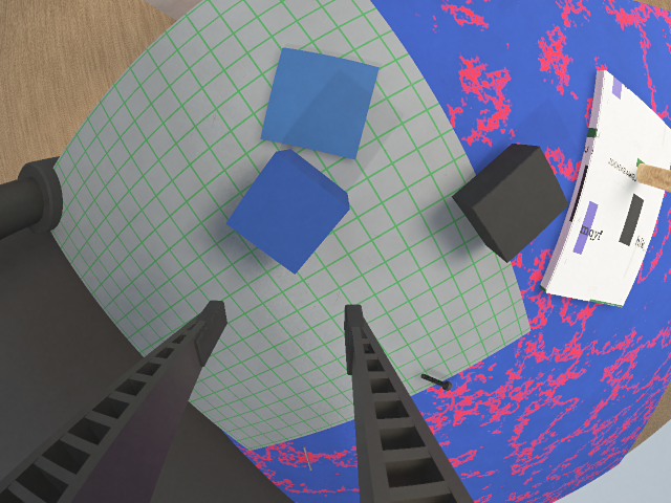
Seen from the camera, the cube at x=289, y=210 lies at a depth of 194 millimeters.
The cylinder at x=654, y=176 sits 187 millimeters from the camera.
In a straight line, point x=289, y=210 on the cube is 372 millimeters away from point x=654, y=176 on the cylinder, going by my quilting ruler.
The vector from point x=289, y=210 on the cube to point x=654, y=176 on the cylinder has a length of 372 millimeters.
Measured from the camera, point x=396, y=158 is 238 millimeters away.
